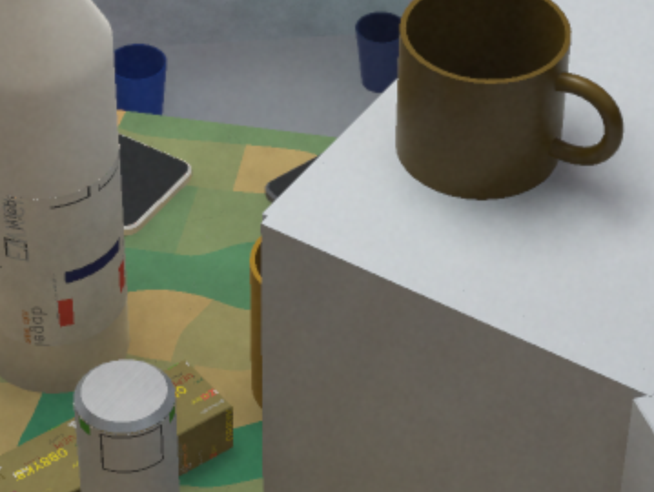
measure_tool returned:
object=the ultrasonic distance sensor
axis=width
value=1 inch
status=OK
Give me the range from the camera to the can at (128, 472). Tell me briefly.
50.3 inches from the camera.

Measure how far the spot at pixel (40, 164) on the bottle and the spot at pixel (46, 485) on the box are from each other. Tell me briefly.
7 inches or so.

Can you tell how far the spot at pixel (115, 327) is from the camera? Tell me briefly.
It's roughly 57.1 inches from the lens.

